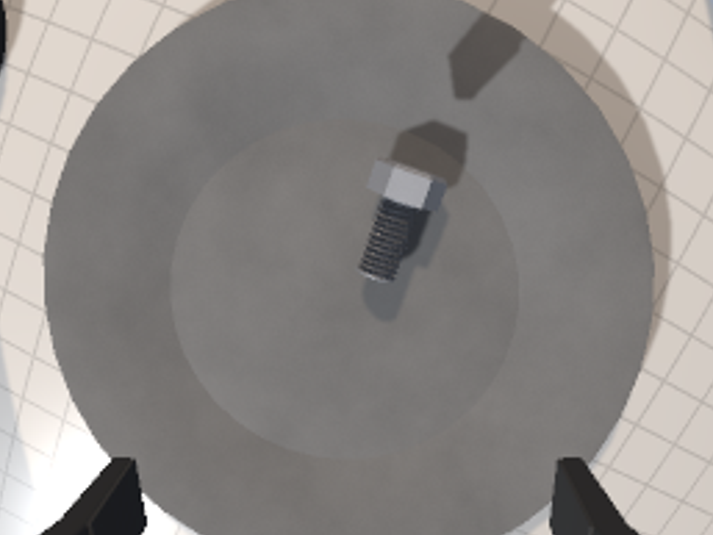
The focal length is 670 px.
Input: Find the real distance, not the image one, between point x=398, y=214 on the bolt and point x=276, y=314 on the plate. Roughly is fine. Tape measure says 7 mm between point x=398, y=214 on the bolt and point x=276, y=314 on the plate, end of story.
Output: I think there's been a mix-up: it looks like 7 centimeters, not 7 mm.
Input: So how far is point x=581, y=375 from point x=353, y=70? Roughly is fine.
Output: Approximately 15 centimeters.
